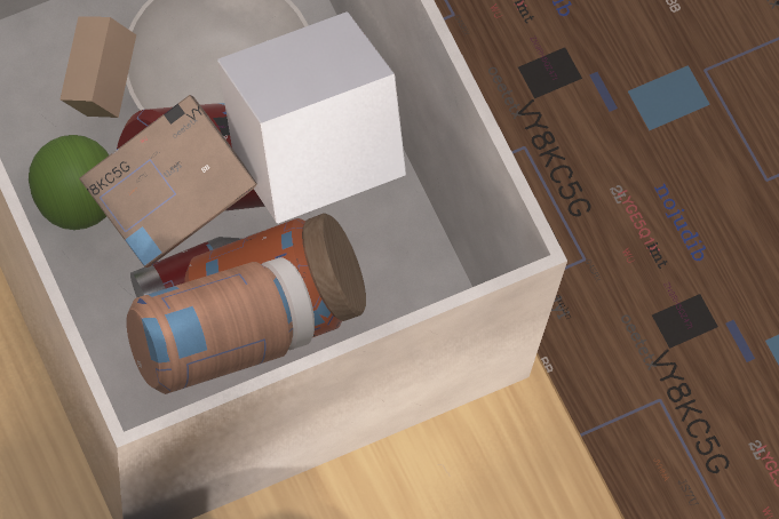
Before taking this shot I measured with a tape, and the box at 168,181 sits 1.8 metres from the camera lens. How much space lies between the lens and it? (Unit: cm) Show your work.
Distance from the camera ≈ 180.0 cm (as stated)
There's nothing to calculate: the depth is 180.0 cm.
